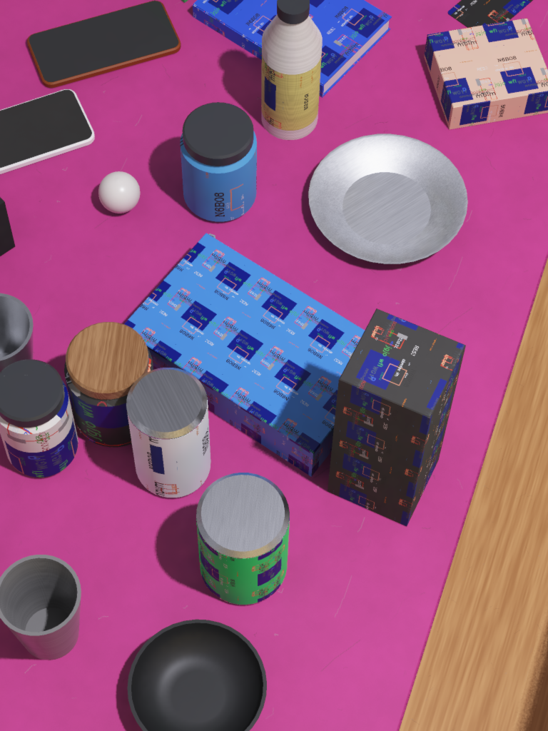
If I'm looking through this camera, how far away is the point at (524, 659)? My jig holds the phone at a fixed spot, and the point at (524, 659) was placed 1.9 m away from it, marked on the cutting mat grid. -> 1.9 m.
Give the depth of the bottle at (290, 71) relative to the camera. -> The depth is 1.41 m.
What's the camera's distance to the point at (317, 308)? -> That's 1.35 m.
